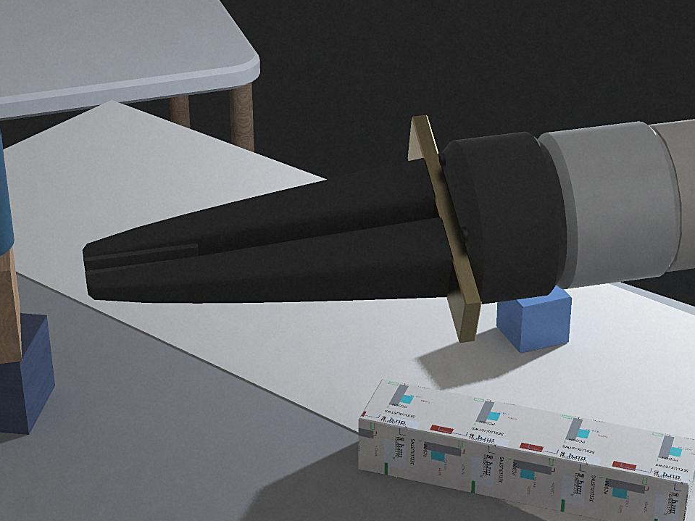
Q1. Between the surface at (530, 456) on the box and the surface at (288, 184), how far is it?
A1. 17 inches

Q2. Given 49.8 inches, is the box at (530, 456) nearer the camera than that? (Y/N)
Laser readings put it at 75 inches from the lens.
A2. N

